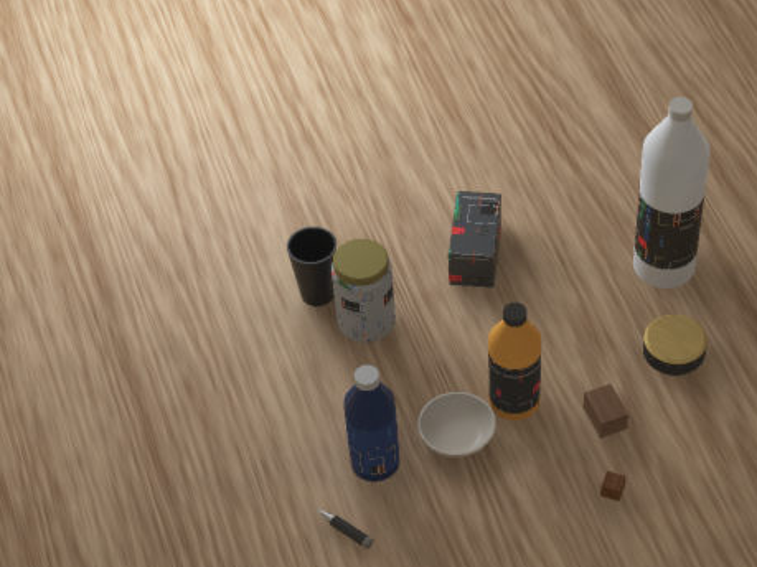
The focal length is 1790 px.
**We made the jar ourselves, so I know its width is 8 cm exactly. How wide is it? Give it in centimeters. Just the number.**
8

